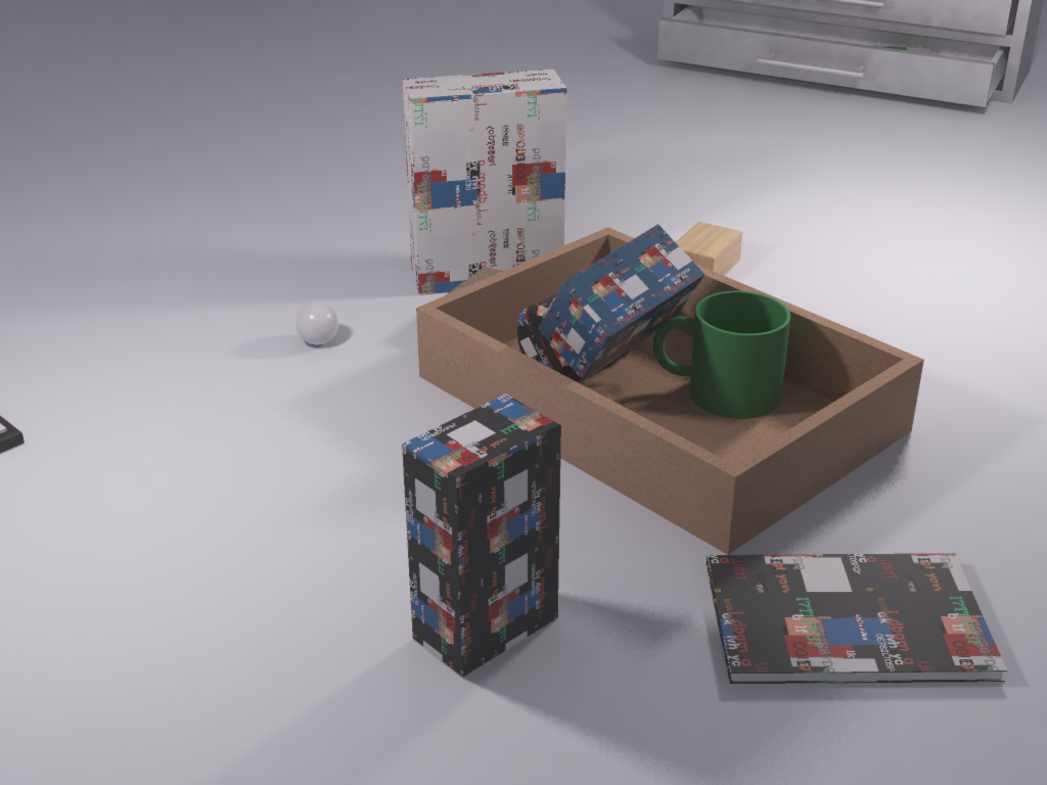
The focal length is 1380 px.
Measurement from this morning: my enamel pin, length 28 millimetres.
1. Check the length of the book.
195 millimetres
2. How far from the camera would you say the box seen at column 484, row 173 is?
1411 millimetres
